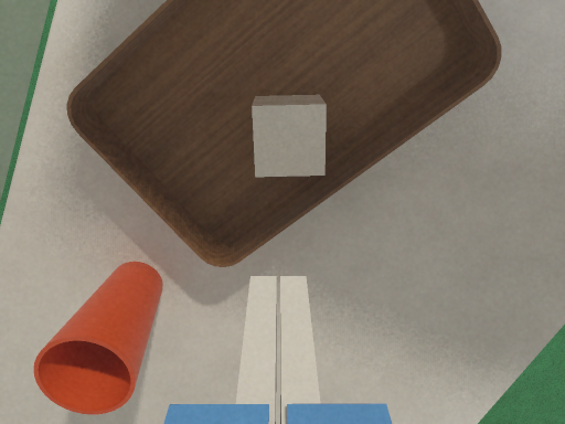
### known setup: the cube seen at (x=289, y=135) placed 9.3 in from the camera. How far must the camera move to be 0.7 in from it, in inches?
8.6

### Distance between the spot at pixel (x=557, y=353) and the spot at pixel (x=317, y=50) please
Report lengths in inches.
48.1

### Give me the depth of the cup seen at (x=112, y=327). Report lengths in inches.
9.3

